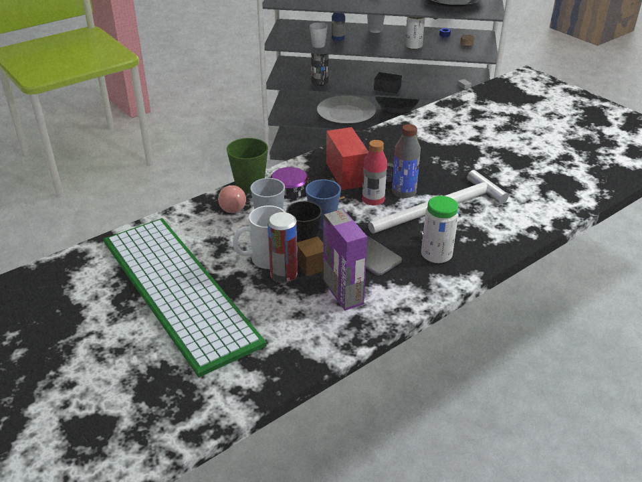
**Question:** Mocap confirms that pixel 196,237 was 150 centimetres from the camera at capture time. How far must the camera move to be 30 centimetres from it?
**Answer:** 120 centimetres

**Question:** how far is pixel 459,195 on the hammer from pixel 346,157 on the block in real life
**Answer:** approximately 26.1 centimetres

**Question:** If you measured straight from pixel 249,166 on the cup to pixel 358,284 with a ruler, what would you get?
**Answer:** approximately 42.4 centimetres

